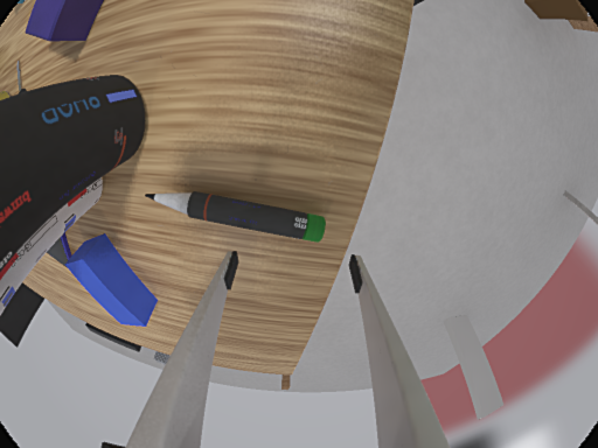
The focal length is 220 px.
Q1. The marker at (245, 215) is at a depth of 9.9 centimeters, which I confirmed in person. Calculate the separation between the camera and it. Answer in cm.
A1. 9.9 centimeters

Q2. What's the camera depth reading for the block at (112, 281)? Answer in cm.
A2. Approximately 11.8 centimeters

